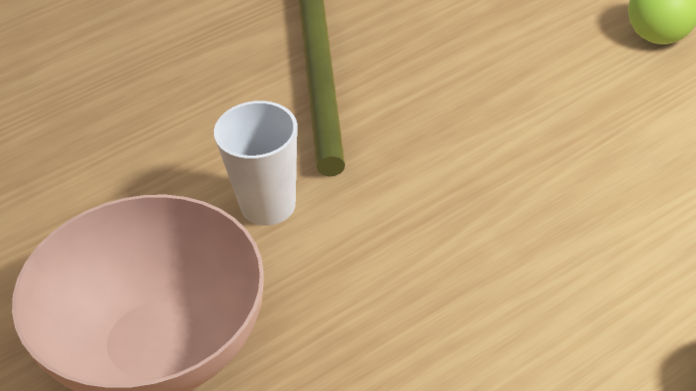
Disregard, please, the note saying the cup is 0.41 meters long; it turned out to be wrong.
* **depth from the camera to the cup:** 1.01 meters
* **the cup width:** 0.06 meters
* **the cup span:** 0.1 meters
